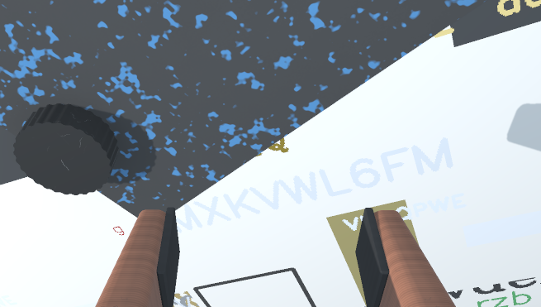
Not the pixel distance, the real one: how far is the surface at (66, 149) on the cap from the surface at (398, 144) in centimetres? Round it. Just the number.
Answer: 14
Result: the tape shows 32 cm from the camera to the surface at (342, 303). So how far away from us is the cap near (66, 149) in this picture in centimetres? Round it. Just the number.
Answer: 23
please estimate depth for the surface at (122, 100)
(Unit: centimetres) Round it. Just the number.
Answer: 22
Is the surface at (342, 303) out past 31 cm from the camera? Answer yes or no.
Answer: yes
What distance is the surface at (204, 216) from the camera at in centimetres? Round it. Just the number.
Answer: 27
